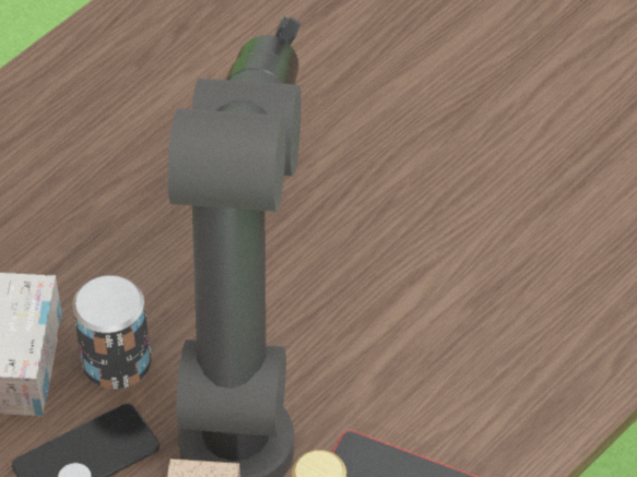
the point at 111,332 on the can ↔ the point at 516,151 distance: 0.6 metres
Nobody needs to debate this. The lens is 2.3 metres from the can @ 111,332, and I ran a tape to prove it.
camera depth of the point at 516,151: 2.6 metres
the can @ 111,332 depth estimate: 2.3 metres
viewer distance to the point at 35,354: 2.3 metres
